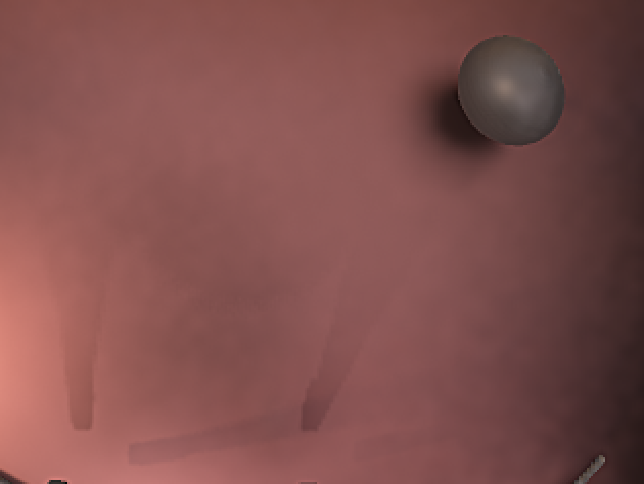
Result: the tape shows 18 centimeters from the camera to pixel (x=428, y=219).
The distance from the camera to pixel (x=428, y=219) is 18 centimeters.
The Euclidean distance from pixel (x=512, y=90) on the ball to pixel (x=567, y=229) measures 7.8 centimeters.
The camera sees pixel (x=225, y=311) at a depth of 16 centimeters.
